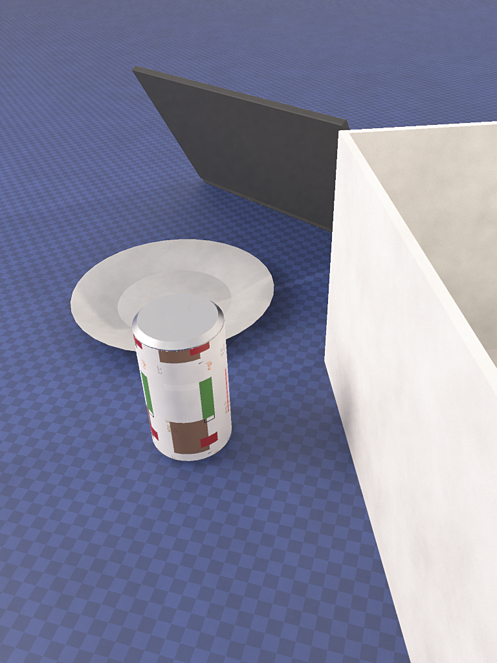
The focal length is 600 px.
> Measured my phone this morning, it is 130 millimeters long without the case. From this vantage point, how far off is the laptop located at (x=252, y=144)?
706 millimeters.
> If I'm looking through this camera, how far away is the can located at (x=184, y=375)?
418 millimeters.
